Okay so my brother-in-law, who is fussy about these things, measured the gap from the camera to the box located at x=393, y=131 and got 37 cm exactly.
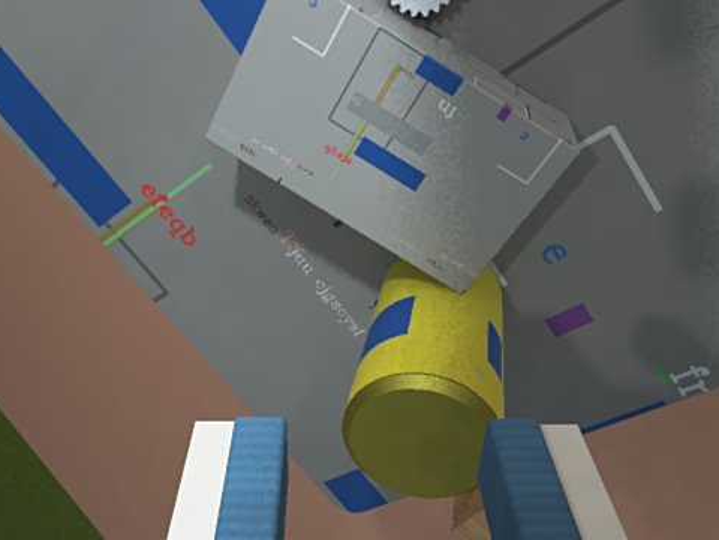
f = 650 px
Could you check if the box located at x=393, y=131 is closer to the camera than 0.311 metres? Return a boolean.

False

